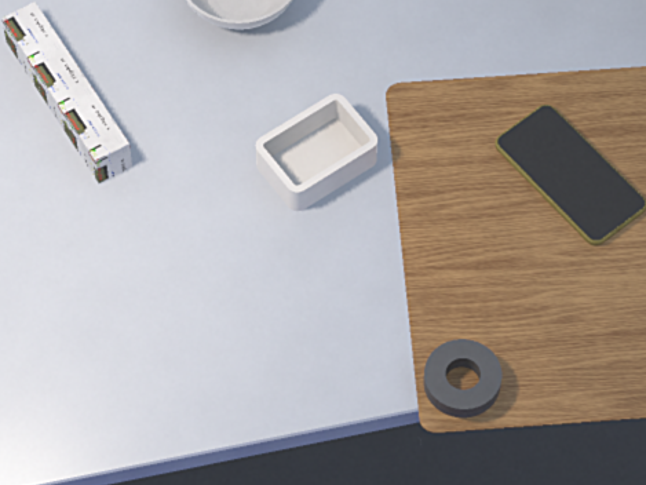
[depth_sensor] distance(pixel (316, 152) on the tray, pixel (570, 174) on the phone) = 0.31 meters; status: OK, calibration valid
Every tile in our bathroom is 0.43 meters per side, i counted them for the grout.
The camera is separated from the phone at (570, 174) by 3.26 meters.
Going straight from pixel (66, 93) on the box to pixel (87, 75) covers 0.09 meters.
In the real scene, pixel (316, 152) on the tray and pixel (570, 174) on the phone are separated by 0.31 meters, point to point.
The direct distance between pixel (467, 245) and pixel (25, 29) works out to 0.6 meters.
